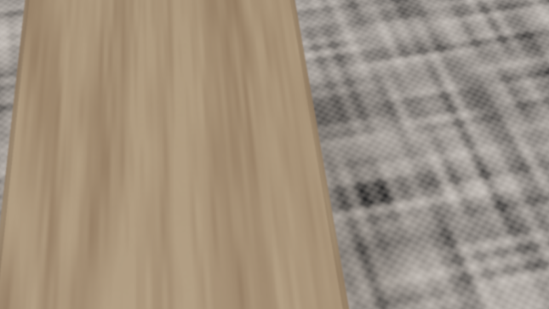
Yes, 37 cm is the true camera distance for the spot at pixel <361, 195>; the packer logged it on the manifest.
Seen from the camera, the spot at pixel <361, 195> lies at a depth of 37 cm.
